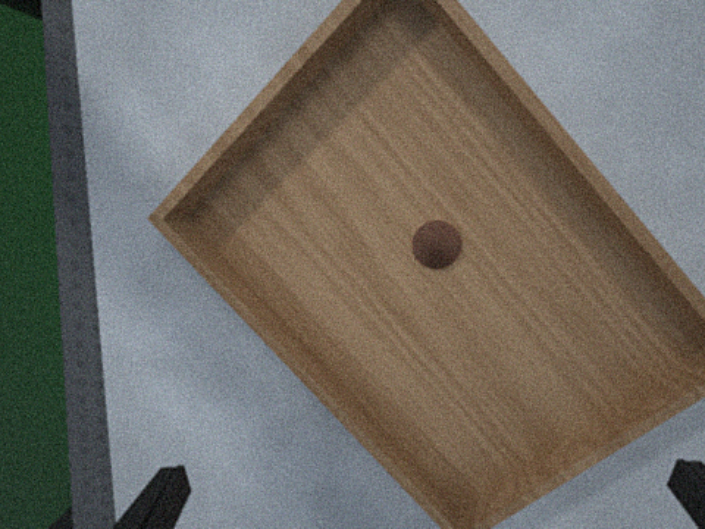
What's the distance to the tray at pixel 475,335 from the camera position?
Roughly 196 millimetres.
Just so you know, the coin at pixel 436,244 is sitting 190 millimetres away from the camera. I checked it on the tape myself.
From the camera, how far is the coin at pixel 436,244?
190 millimetres.
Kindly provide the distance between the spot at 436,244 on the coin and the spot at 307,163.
Roughly 76 millimetres.
